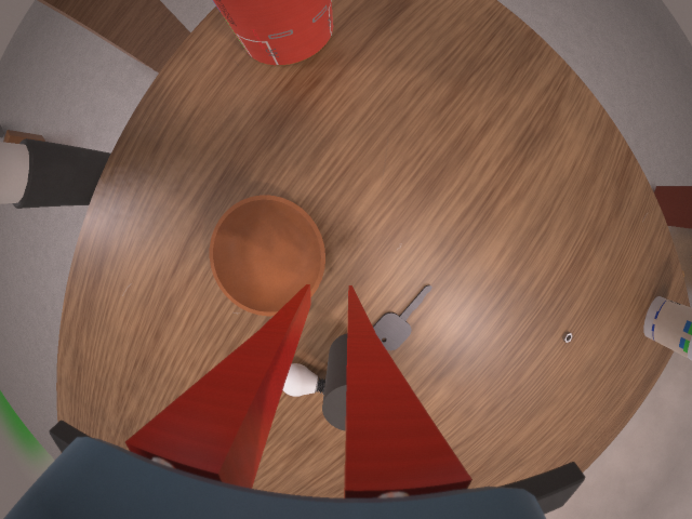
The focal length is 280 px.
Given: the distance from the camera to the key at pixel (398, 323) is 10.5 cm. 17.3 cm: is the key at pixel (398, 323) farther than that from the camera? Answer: No.
